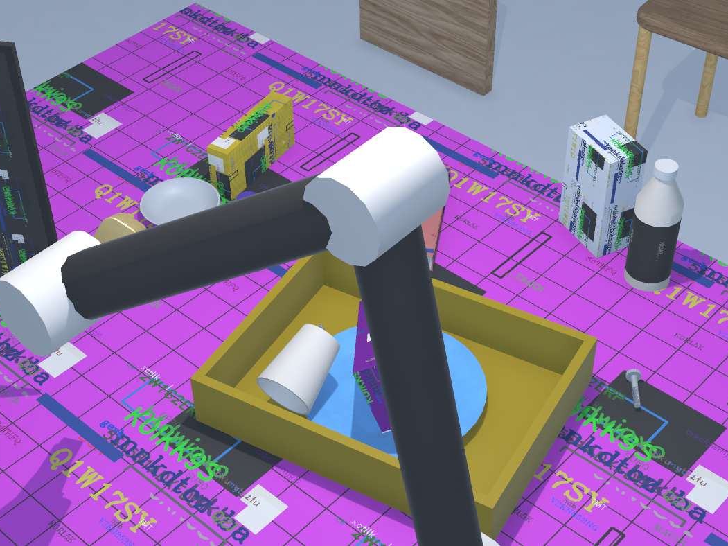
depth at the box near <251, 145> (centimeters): 192
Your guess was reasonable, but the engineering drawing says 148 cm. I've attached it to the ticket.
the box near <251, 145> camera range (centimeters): 148
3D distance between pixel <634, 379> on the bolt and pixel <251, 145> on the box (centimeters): 51
